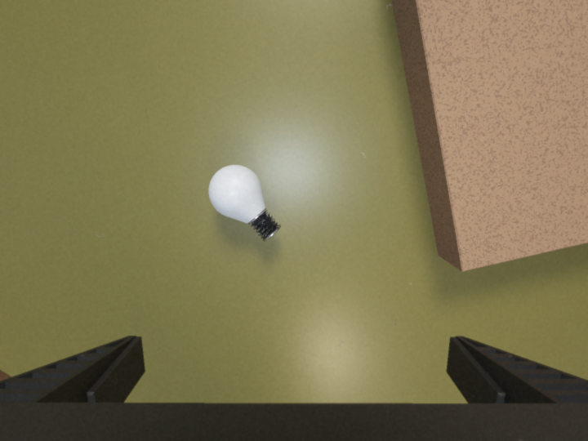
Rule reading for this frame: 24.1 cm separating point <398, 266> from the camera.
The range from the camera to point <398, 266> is 24.1 cm.
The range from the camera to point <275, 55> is 21.6 cm.
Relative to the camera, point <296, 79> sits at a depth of 21.8 cm.
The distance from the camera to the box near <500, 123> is 18.5 cm.
